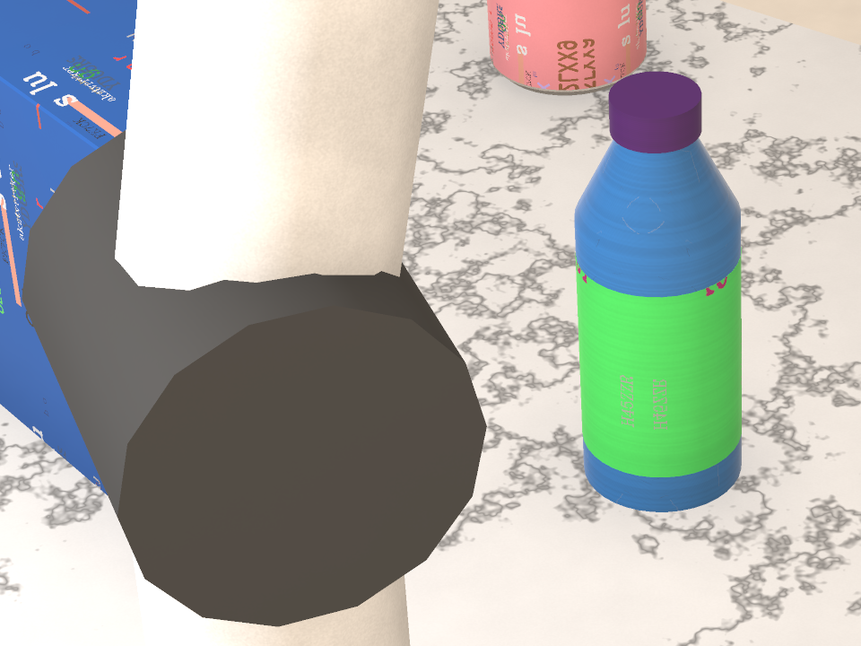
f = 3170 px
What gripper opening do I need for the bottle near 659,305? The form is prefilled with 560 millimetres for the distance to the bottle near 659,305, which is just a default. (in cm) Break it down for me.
Distance ≈ 105.0 cm
Endpoints: (576, 293), (741, 289)
Size in pixels = √((741 − 576)² + (293 − 289)²) = 165 px
Actual size = distance × size in pixels / focal length = 105.0 × 165 / 3170 = 5.5 cm
